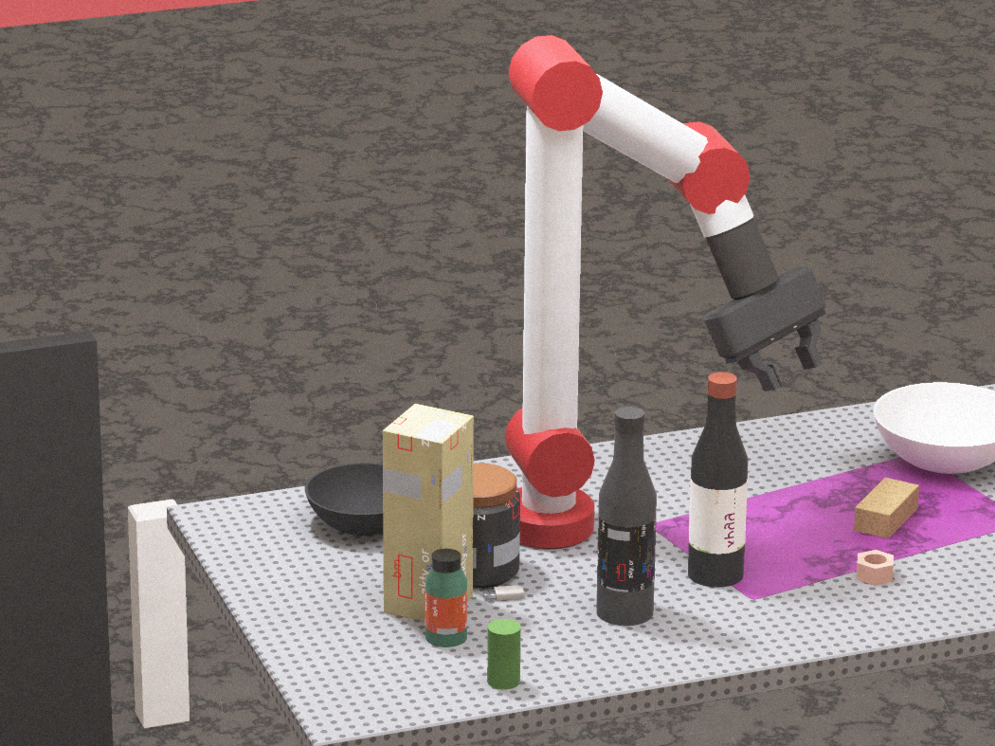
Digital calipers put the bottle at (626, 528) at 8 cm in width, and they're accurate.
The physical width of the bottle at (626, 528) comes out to 8 cm.
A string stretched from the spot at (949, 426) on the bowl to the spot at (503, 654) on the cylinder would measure 106 cm.
